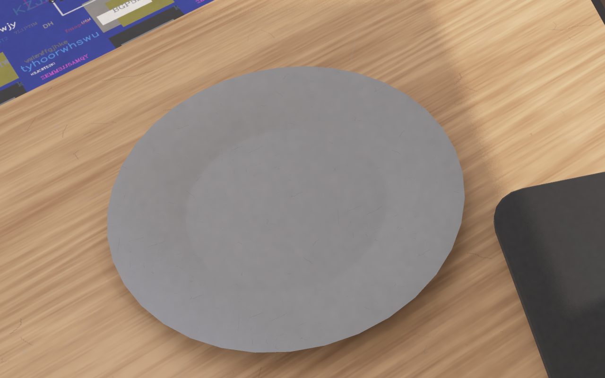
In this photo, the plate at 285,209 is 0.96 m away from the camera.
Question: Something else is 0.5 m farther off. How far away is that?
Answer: 1.46 m

